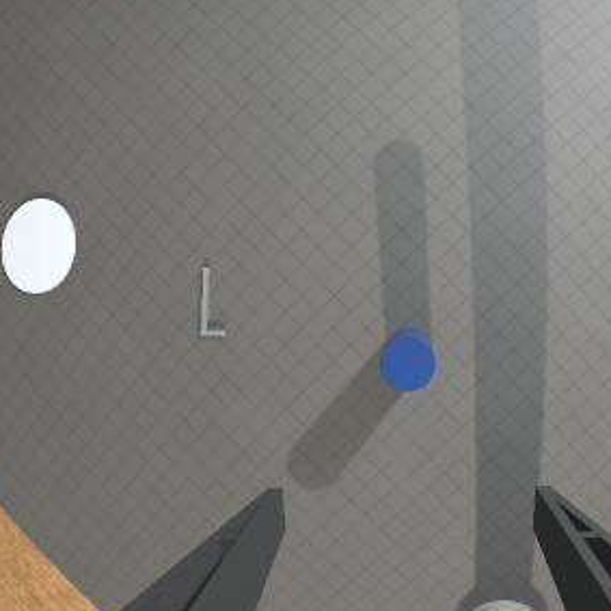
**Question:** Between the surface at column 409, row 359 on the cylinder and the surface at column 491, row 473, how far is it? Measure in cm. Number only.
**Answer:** 15.7

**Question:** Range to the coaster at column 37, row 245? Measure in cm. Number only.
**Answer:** 52.8

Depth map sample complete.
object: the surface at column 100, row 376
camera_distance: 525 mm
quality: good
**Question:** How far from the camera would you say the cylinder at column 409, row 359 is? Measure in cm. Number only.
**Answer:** 38.7

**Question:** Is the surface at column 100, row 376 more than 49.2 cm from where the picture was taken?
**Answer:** Yes.

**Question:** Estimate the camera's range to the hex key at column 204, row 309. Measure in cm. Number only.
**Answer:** 49.8

